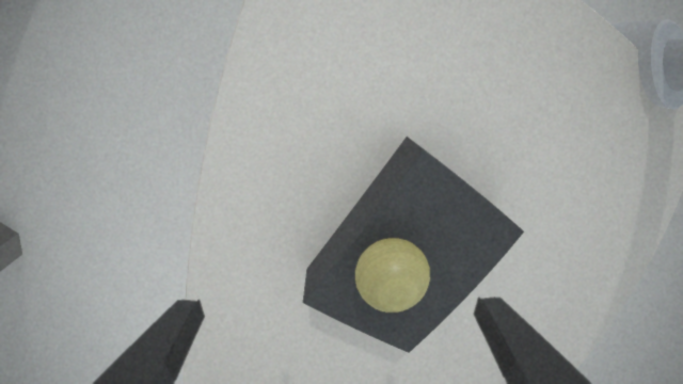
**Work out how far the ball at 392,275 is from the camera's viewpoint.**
about 16 cm

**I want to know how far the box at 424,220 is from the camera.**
about 19 cm

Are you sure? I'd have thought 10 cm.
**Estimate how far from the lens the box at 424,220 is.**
about 19 cm

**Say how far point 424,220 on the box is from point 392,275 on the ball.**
about 5 cm

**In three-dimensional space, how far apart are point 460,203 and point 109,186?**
about 104 cm

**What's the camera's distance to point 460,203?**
about 19 cm

